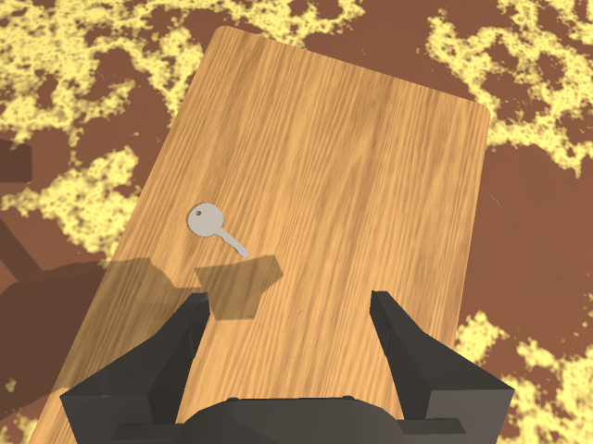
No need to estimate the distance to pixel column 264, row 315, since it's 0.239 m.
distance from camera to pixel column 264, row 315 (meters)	0.239
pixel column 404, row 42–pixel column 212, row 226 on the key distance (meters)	0.251
